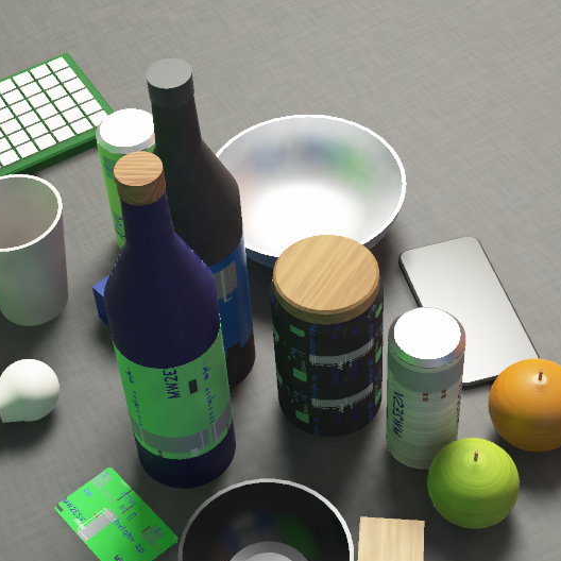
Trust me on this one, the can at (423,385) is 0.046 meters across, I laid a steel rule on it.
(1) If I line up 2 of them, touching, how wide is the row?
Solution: That would be 0.092 meters.
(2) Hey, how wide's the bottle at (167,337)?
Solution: 0.065 meters
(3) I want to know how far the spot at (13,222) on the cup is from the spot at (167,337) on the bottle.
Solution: Straight line: 0.266 meters.
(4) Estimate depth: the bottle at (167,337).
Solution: The camera is 0.792 meters from the bottle at (167,337).
